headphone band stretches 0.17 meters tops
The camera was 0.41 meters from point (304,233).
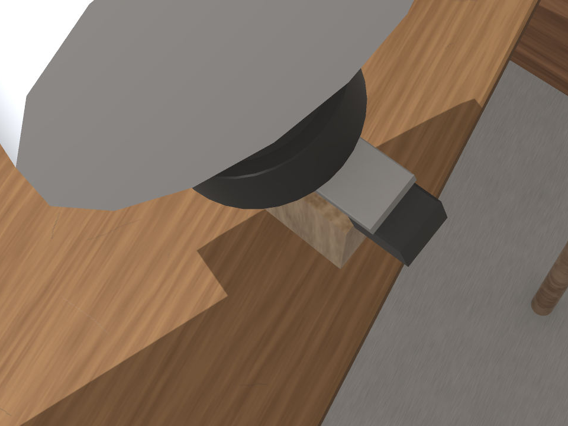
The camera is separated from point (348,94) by 0.305 meters.
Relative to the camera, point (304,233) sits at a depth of 0.41 meters.
